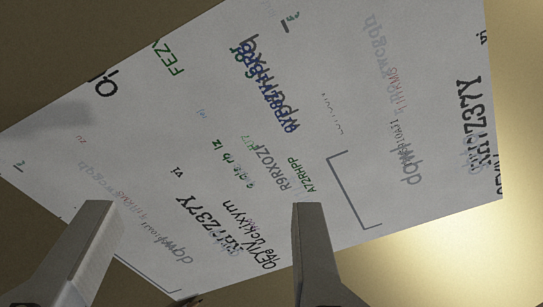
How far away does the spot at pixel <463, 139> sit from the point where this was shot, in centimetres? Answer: 20.4 centimeters.
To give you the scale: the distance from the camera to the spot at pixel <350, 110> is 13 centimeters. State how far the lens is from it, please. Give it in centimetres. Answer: 13 centimeters.
